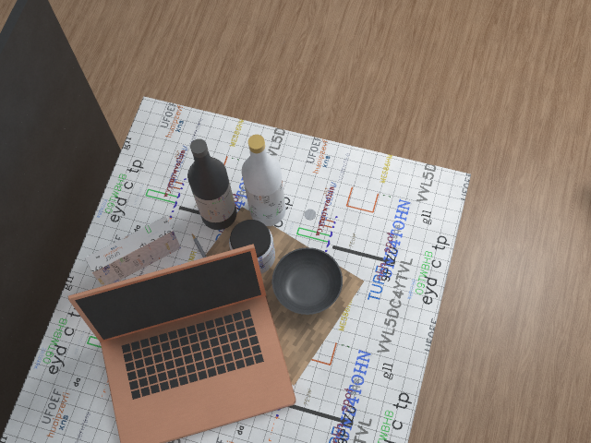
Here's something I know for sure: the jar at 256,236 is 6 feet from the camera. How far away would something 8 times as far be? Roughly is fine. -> 48 feet
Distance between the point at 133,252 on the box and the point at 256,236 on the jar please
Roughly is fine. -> approximately 1 foot
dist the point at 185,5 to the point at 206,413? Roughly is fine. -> approximately 6 feet
